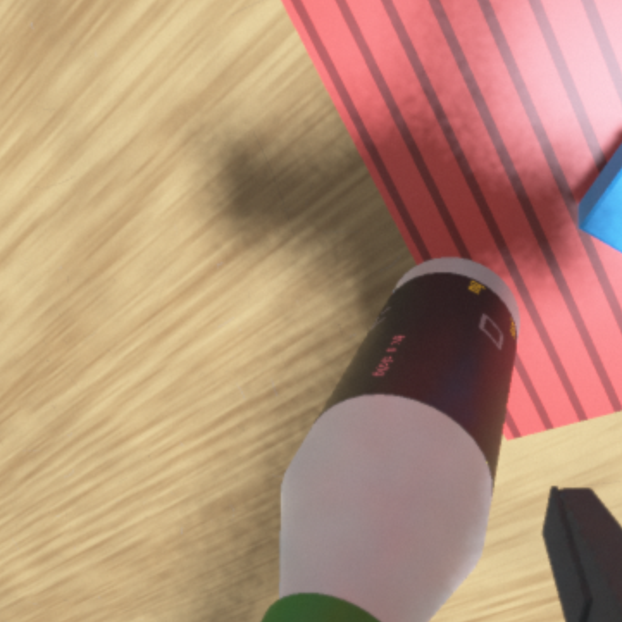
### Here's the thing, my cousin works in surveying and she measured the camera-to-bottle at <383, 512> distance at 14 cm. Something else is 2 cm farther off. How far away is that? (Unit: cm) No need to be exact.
16

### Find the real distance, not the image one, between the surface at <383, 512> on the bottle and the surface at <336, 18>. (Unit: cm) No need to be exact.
17

